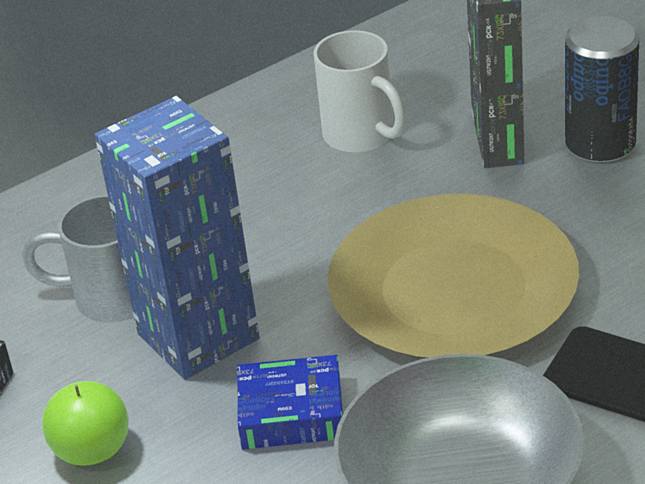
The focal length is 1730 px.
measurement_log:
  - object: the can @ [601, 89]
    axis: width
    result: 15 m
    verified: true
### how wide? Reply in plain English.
That 15 m doesn't fit this picture. I'd estimate 0.06 m.

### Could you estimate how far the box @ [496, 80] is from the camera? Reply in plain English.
Approximately 1.54 m.

